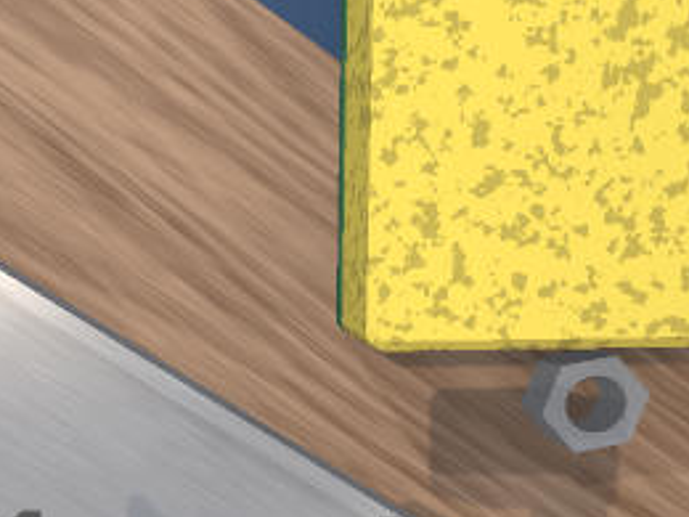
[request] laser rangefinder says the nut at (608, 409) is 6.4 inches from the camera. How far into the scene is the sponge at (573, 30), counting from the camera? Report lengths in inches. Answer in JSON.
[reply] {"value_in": 5.1}
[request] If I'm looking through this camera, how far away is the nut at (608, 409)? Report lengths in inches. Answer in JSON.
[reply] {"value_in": 6.4}
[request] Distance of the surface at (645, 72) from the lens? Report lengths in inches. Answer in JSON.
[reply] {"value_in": 5.2}
